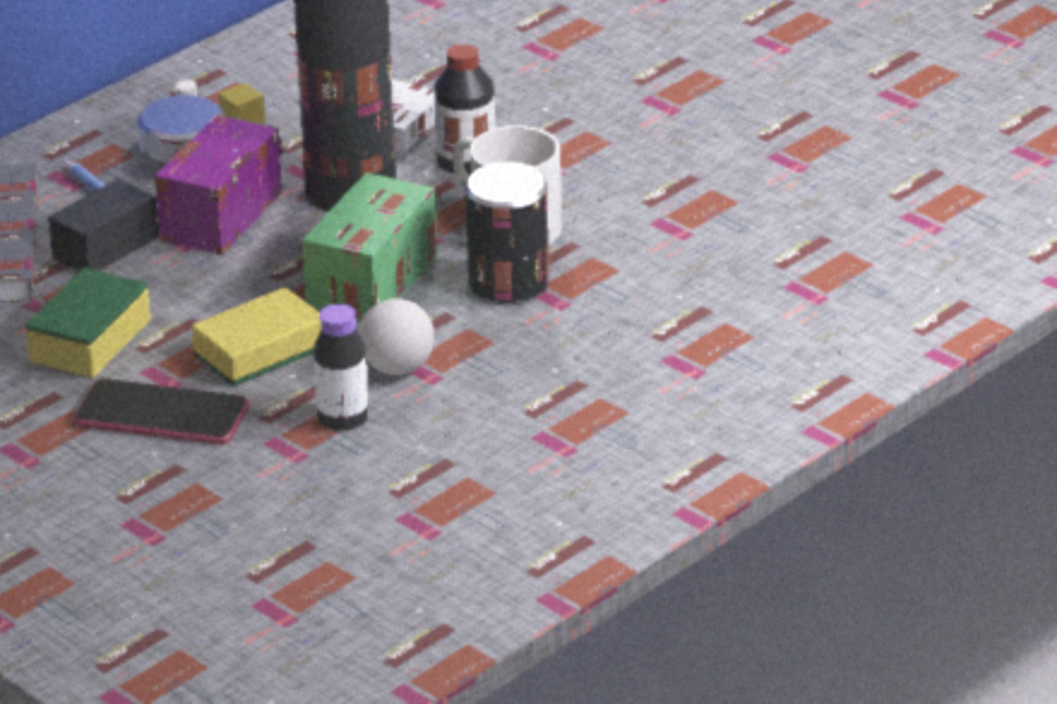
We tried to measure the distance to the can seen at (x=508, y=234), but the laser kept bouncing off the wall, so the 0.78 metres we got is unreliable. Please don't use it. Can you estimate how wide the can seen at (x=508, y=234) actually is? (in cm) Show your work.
Distance ≈ 361.2 cm
Endpoints: (467, 234), (546, 234)
Span in the image = 546 − 467 = 79 px
Focal length ≈ 4020 px
Actual span = distance × span in the image / focal length = 361.2 × 79 / 4020 = 7.1 cm
